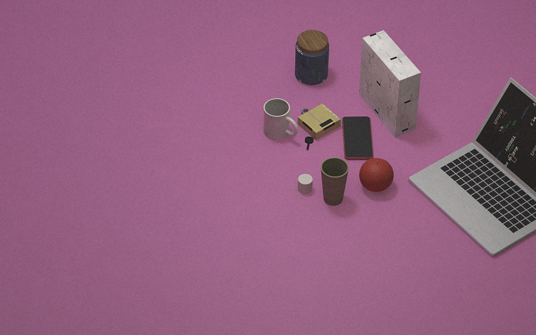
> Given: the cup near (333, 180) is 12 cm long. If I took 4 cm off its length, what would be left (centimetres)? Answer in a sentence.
It works out to 8 cm.
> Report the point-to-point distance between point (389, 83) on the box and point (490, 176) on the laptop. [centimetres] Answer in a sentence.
Measured point to point, point (389, 83) on the box and point (490, 176) on the laptop are 34 cm apart.
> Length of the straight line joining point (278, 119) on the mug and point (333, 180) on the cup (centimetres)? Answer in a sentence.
Measured in 3D, the distance from point (278, 119) on the mug to point (333, 180) on the cup is 27 cm.
